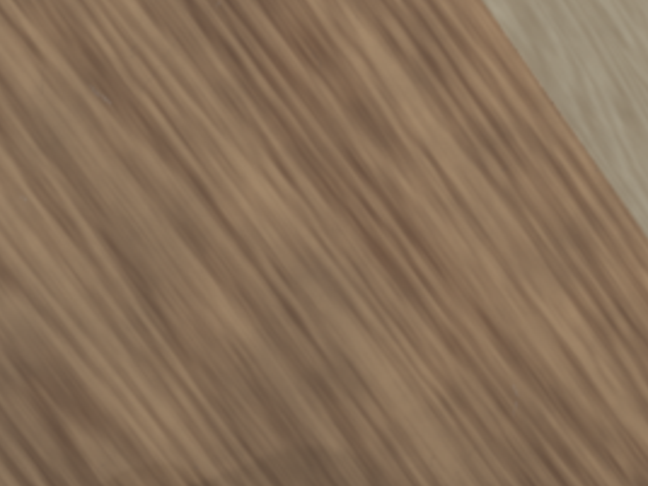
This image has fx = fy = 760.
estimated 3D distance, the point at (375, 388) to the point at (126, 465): 123 mm
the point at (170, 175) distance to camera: 362 mm
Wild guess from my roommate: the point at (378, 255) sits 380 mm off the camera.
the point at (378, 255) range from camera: 367 mm
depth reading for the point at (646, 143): 1383 mm
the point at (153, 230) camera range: 358 mm
